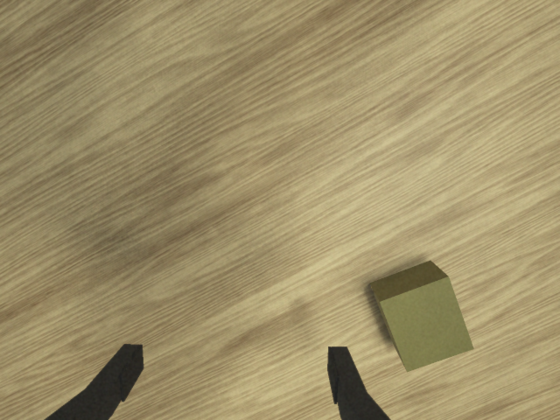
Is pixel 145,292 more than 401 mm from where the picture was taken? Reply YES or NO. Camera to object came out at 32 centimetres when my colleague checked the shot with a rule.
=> NO
